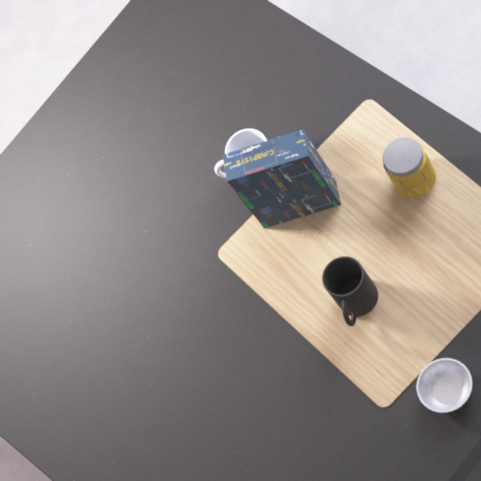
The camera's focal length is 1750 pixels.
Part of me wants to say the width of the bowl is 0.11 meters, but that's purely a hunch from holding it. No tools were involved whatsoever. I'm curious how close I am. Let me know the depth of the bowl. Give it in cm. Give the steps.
Actual size ~ 9.8 cm
Opposite edges: (417, 385), (471, 385)
Size in pixels = 471 - 417 = 54 px
Depth = focal length * actual size / size in pixels = 1750 * 9.8 / 54 = 317.6 cm
